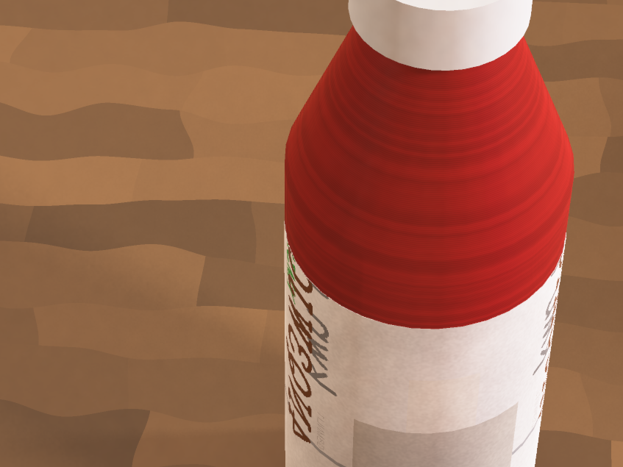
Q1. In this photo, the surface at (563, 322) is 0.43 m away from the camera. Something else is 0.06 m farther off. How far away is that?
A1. 0.49 m.

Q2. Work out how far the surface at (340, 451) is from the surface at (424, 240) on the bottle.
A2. 0.054 m.

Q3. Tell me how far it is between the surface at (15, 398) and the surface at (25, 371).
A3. 0.006 m.

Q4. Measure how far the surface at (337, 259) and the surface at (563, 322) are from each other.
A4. 0.118 m.

